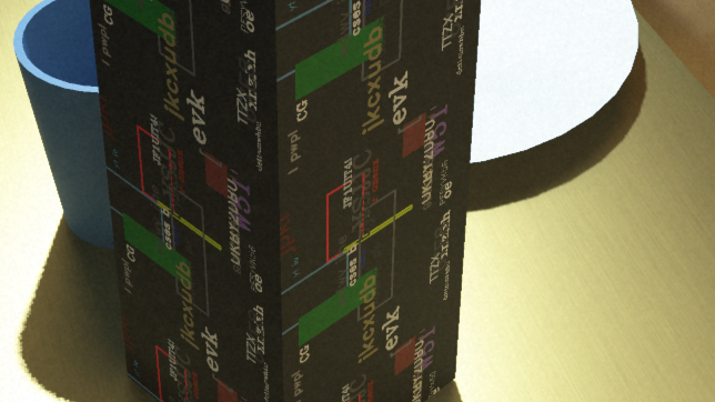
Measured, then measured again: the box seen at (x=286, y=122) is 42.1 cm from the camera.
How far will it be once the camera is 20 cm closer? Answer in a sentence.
It works out to 22.1 cm.
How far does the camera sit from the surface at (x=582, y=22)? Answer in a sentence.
The camera depth at the surface at (x=582, y=22) is 69.1 cm.
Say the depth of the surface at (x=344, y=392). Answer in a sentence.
The depth of the surface at (x=344, y=392) is 50.5 cm.
